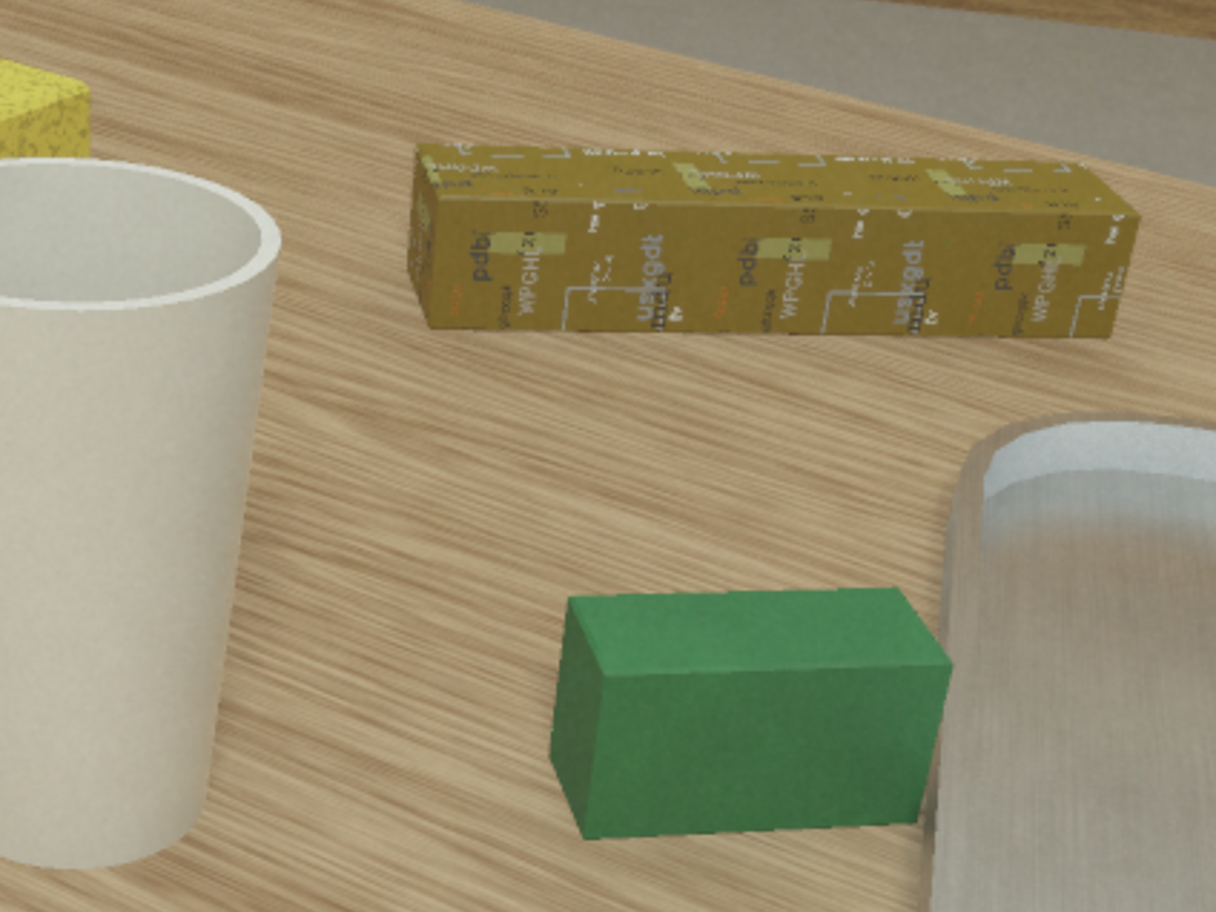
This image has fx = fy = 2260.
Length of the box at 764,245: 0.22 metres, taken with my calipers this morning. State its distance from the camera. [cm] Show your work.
Physical span = 22.0 cm (from the question)
Opposite edges: (411, 235), (1128, 256)
Span in the image = sqrt((1128 - 411)^2 + (256 - 235)^2) = 717 px
Depth = focal length * physical span / span in the image = 2260 * 22.0 / 717 = 69.3 cm
